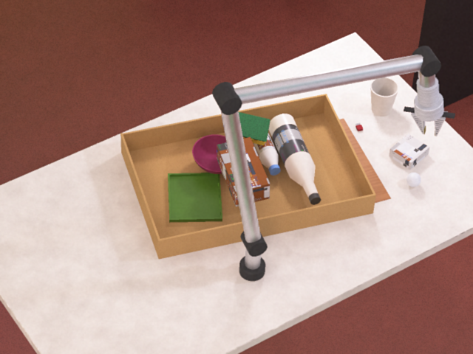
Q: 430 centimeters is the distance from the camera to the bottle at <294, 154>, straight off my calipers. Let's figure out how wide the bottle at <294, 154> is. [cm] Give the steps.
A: Depth = 430.0 cm (as stated)
Opposite edges: (284, 165), (309, 154)
Apparent span = sqrt((309 - 284)^2 + (165 - 154)^2) = 27 px
Focal length: about 1570 px
Actual span = depth * apparent span / focal length = 430.0 * 27 / 1570 = 7.4 cm
